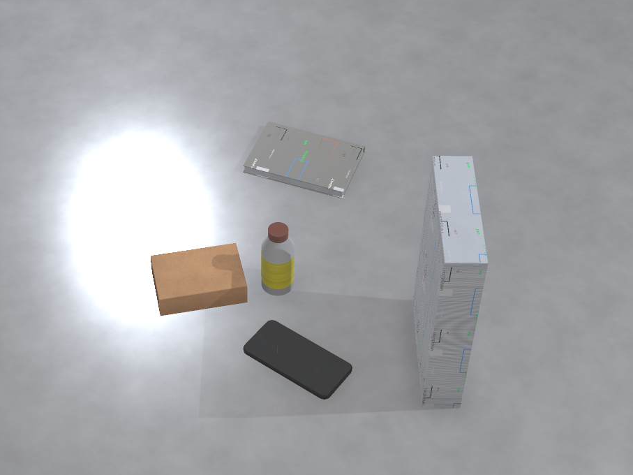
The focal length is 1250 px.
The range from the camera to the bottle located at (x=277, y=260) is 1.82m.
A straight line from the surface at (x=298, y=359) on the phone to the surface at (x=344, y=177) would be 0.38m long.
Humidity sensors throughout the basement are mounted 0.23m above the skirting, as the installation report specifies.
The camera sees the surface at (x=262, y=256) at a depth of 1.84m.
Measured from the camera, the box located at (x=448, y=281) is 1.55m away.
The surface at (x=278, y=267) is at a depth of 1.83m.
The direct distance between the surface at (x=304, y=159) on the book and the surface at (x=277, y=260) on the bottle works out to 0.29m.
